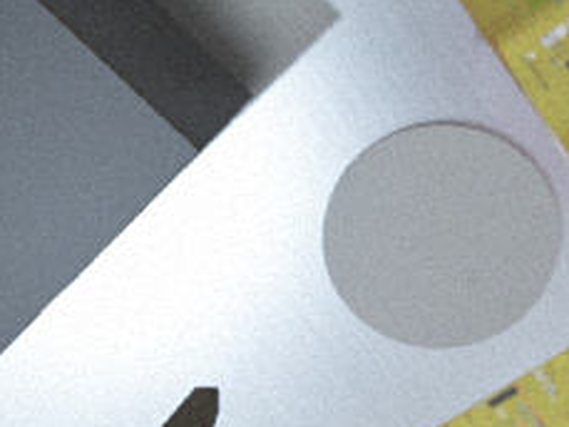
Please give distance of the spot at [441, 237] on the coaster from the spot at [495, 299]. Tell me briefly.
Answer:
Estimated: 33 mm.
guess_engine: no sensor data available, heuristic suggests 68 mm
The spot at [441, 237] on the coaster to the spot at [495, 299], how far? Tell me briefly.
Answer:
About 33 mm.
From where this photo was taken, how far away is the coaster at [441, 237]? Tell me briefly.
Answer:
Somewhere near 322 mm.
